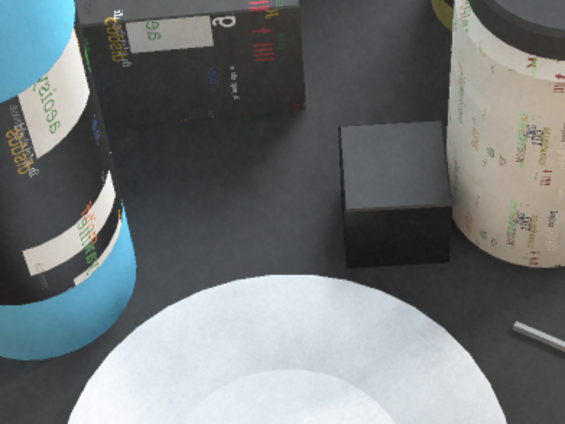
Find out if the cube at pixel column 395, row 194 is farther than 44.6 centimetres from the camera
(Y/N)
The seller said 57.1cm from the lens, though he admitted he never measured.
Y.
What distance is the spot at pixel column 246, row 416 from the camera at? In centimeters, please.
58.1
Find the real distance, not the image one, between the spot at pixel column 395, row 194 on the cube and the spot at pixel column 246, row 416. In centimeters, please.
9.9
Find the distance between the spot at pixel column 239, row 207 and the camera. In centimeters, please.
64
